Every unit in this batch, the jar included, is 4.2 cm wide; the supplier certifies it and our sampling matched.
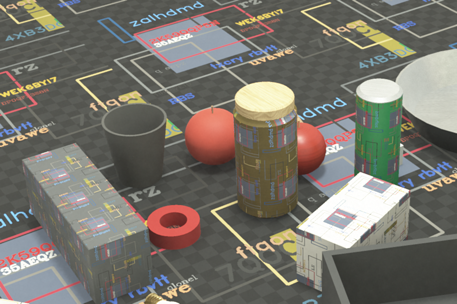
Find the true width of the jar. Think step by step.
Real size = 4.2 cm (from the question)
So the width is 4.2 cm.
